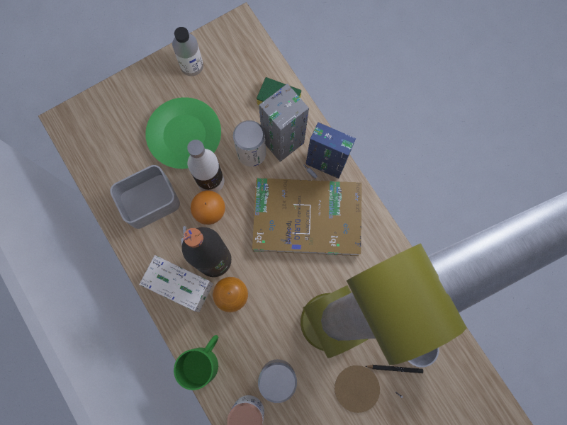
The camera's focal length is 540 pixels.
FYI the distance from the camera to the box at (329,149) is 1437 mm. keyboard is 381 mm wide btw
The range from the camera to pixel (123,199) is 1613 mm.
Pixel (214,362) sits 1441 mm from the camera.
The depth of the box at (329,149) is 1437 mm.
